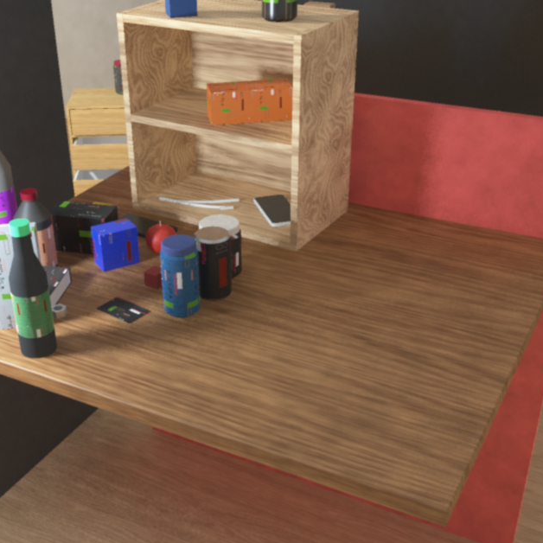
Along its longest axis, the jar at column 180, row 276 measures 0.5 ft.
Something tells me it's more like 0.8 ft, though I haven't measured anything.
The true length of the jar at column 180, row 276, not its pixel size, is 0.5 ft.
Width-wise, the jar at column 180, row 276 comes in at 0.2 ft.
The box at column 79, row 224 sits 5.6 ft from the camera.
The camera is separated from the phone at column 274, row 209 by 6 ft.
